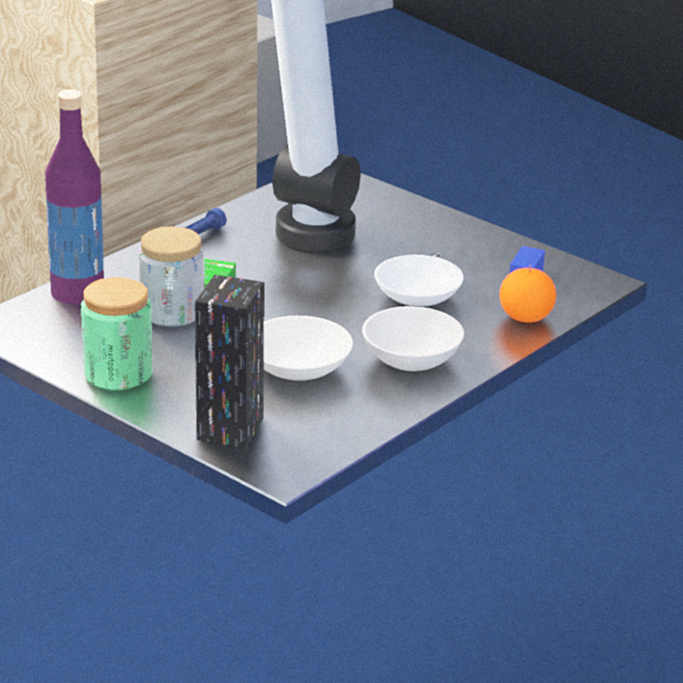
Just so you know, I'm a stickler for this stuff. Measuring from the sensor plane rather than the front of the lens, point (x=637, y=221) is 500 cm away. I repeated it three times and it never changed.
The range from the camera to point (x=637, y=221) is 500 cm.
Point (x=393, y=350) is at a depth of 271 cm.
